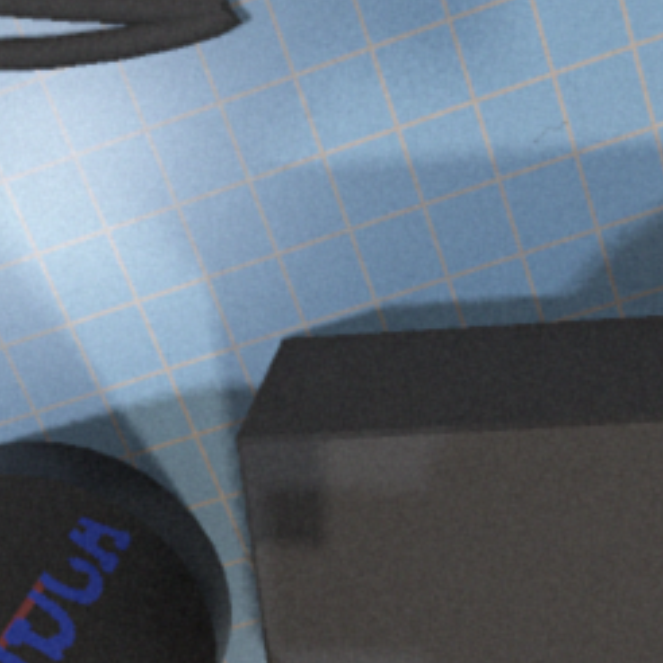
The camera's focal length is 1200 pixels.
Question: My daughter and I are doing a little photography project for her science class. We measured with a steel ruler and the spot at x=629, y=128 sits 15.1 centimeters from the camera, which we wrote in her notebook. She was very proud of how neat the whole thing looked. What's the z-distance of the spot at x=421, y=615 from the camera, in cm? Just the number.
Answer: 13.1

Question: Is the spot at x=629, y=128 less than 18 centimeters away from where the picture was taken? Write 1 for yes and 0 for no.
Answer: 1

